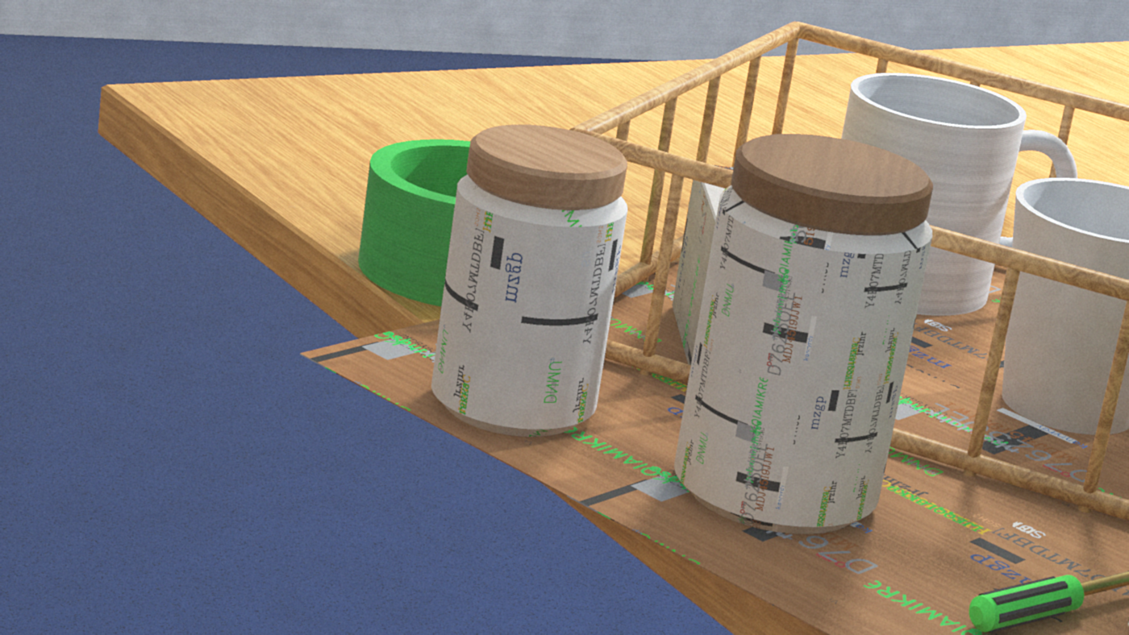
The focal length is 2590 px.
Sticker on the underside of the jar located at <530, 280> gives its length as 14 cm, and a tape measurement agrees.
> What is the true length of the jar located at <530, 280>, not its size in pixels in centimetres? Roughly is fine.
14 cm.
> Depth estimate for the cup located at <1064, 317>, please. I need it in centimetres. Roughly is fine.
124 cm.
